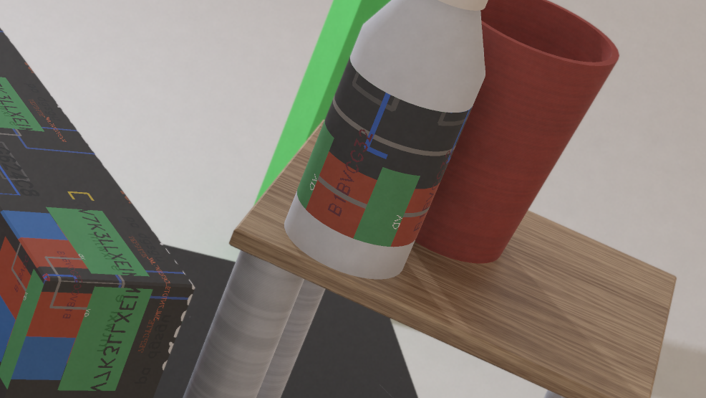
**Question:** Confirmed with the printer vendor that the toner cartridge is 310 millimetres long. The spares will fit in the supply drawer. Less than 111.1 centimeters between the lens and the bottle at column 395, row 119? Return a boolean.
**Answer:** true

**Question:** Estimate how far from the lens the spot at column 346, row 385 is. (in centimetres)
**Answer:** 128.1 centimeters

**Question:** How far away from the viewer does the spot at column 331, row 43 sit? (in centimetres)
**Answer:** 320.4 centimeters

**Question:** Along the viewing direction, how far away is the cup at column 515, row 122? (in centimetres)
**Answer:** 79.9 centimeters

